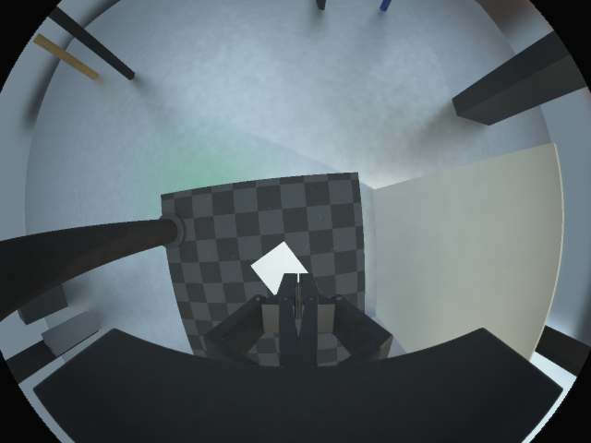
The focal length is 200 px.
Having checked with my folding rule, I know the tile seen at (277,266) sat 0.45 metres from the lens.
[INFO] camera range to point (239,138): 1.06 metres
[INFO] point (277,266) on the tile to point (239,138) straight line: 0.887 metres
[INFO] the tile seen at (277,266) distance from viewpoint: 0.45 metres
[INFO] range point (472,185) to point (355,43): 1.404 metres
